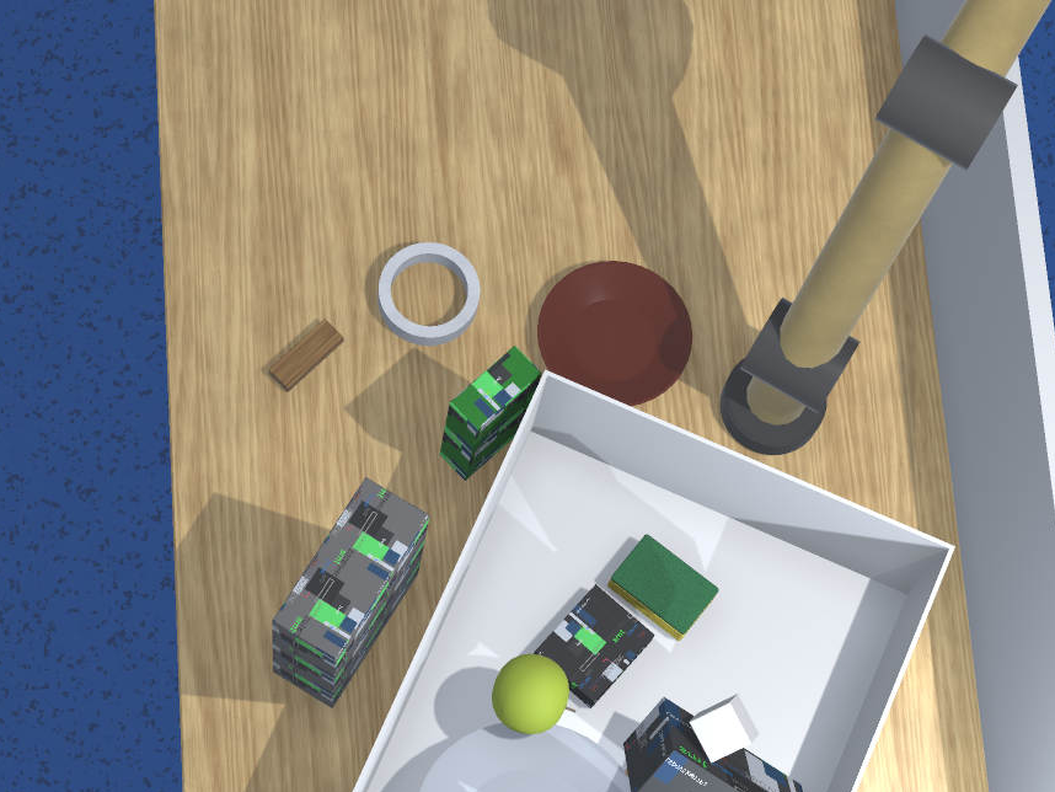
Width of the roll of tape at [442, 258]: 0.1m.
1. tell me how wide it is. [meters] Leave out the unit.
0.1
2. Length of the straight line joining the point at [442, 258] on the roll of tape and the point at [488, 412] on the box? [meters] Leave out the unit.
0.26
